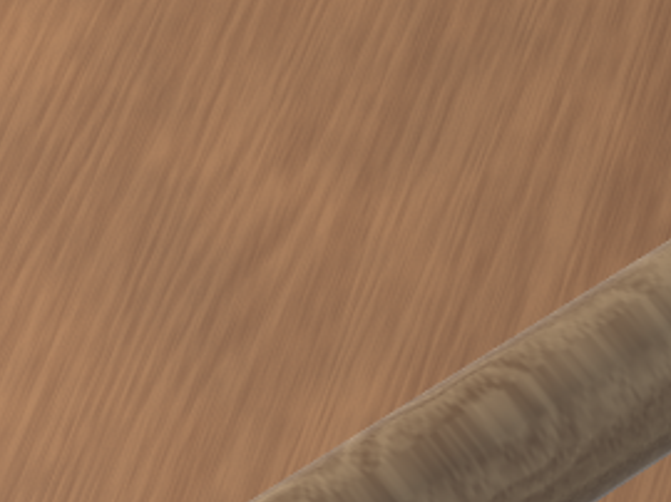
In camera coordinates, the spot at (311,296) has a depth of 890 millimetres.
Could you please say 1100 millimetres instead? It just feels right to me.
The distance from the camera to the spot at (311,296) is 890 millimetres.
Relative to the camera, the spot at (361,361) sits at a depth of 879 millimetres.
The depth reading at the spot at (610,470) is 371 millimetres.
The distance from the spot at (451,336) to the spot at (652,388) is 513 millimetres.
